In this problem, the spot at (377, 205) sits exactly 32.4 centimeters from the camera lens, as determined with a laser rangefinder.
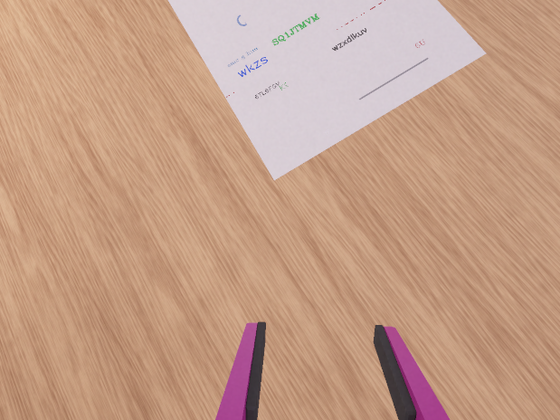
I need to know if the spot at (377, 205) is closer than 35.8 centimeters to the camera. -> yes
